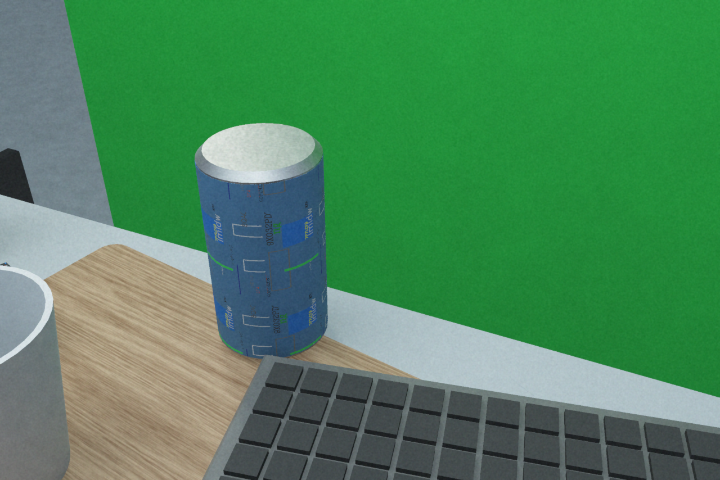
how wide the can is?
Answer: Approximately 63 mm.
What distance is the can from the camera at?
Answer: 351 mm or so.
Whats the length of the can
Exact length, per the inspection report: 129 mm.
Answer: It's 129 mm, as stated.
